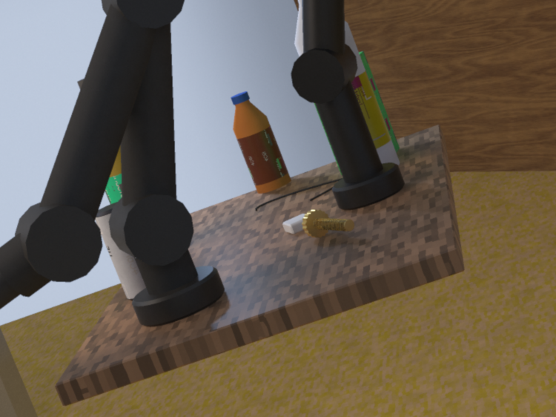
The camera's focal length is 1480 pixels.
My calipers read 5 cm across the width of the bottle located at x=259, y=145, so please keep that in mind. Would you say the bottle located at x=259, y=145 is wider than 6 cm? nope
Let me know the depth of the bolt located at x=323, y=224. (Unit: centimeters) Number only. 165
